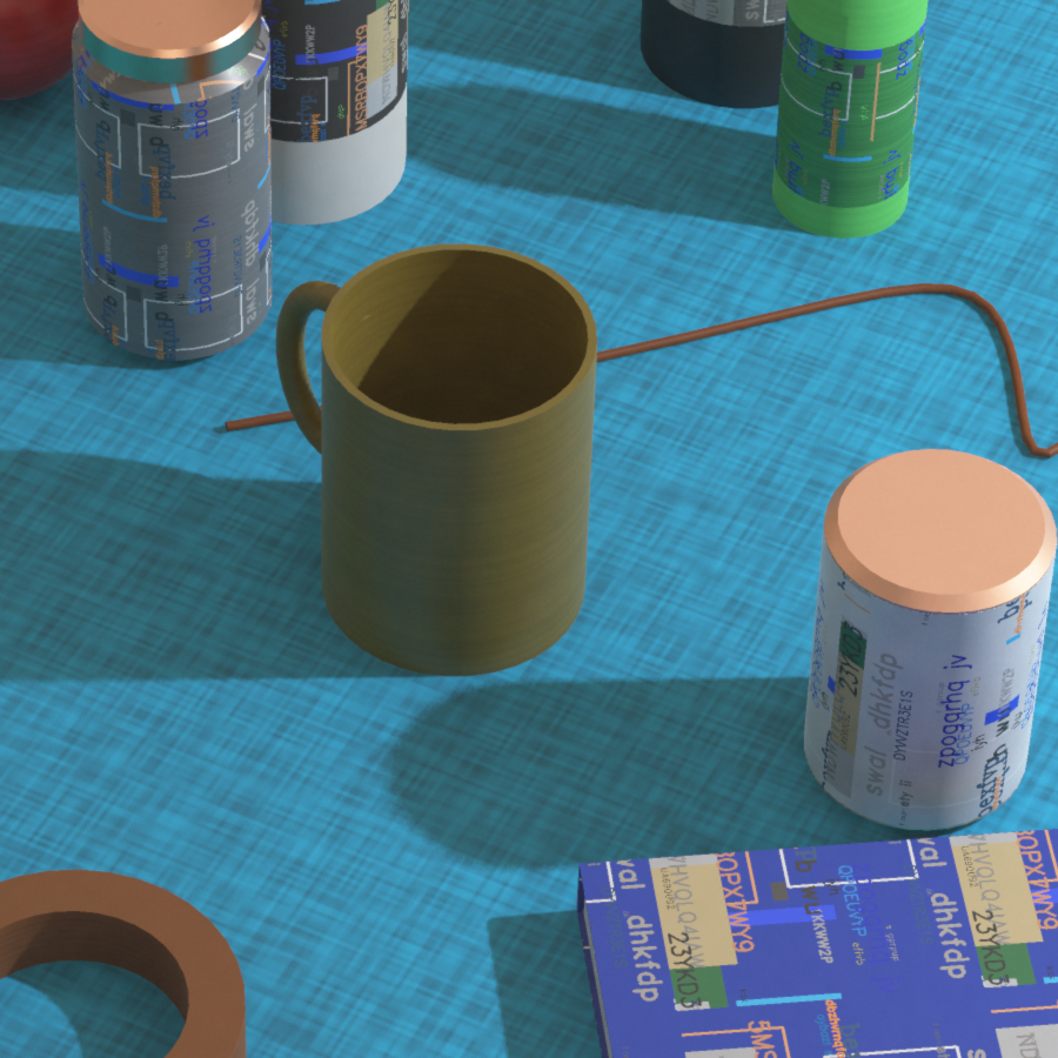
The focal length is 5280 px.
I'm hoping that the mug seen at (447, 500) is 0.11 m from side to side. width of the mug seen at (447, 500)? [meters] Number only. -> 0.09
